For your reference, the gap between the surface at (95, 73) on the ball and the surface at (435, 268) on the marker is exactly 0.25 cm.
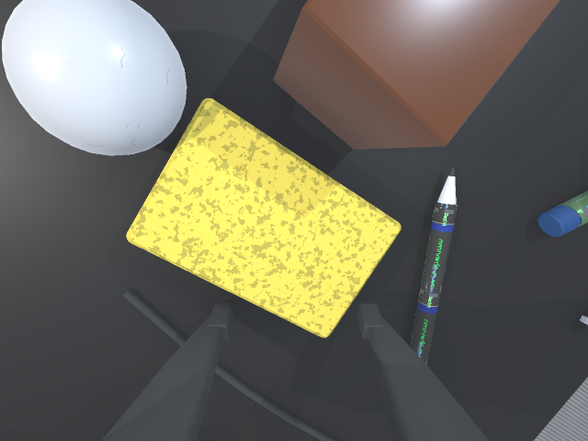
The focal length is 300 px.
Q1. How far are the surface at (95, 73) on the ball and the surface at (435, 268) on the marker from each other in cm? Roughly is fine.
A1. 0.25 cm can't be right. It looks like about 19 cm.

